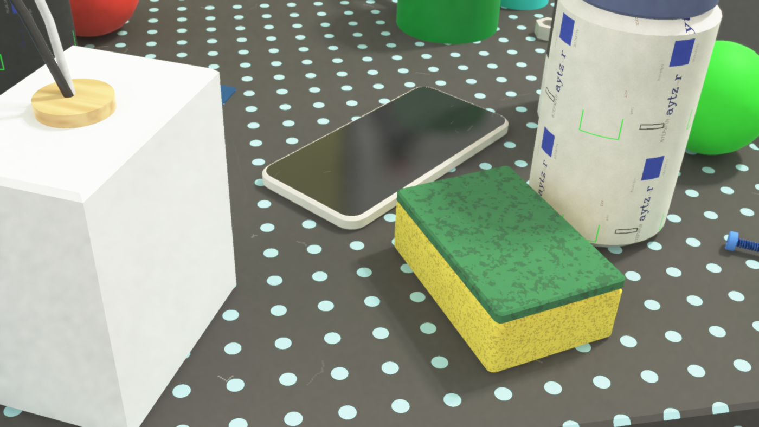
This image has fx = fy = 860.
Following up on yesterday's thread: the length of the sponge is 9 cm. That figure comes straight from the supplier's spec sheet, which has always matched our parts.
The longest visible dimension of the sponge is 9 cm.
